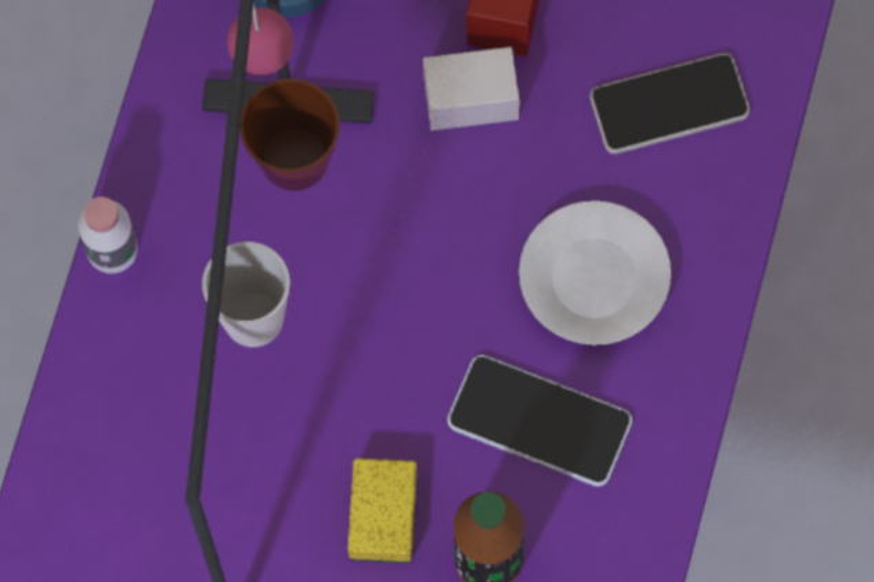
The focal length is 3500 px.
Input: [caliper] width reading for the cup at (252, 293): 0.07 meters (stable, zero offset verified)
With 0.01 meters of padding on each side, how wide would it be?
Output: 0.09 meters
